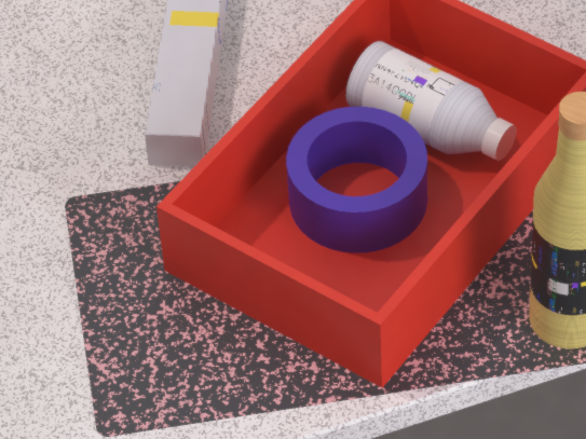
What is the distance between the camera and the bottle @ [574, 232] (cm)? 196
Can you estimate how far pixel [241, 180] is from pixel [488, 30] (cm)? 23
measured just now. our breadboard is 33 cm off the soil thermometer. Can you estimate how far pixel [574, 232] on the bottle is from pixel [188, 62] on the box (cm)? 40
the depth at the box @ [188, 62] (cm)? 221
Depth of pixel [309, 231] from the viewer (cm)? 213
